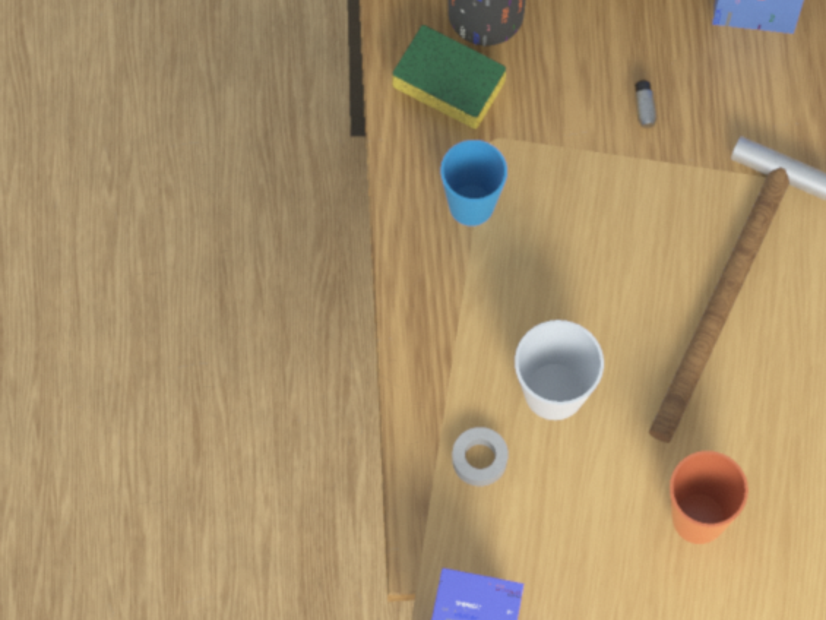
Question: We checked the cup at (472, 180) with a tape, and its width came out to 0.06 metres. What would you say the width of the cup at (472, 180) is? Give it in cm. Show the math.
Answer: Actual size ~ 6.0 cm (as stated)
So the width is 6.0 cm.
